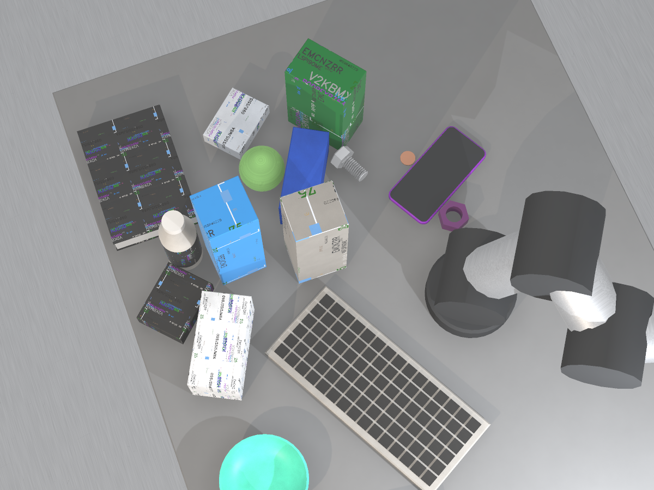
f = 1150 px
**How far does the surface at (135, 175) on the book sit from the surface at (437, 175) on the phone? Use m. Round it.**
roughly 0.4m

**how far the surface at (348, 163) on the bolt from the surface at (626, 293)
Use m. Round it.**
Somewhere around 0.5m.

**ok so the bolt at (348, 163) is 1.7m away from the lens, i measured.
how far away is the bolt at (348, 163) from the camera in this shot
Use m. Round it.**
1.7m, as you mentioned.

